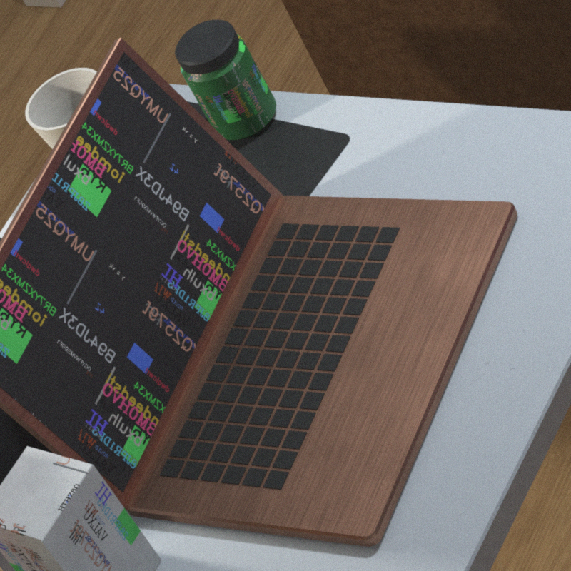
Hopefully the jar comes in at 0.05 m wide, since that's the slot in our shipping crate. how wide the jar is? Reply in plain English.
It measures about 0.06 m.
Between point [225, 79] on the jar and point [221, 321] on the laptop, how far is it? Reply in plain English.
I get 0.24 m.
